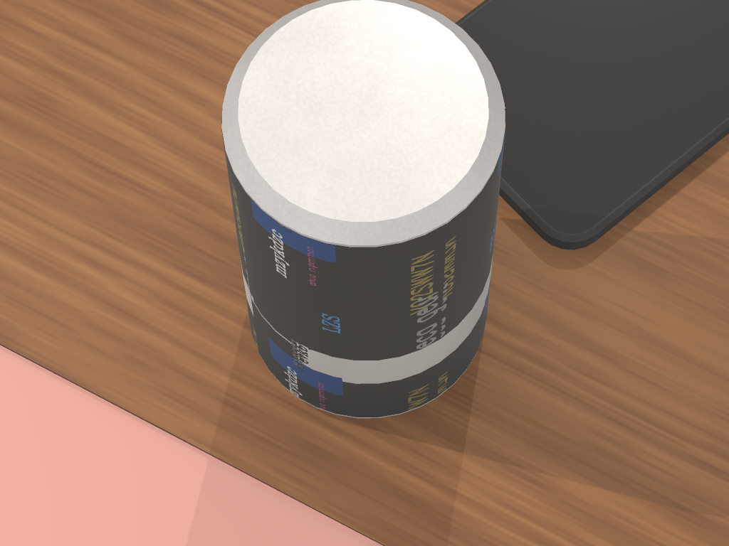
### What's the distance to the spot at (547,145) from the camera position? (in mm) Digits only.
653

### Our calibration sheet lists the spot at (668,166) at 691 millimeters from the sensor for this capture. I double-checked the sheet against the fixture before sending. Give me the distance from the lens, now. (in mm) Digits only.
691

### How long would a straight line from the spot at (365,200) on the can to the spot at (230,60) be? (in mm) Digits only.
176

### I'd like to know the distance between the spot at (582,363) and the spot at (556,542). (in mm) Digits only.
56

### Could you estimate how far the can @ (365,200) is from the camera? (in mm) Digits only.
553

